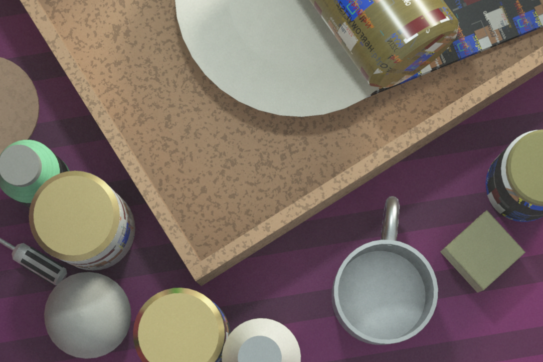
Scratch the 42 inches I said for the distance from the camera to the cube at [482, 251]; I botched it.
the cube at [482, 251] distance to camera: 48.2 inches.
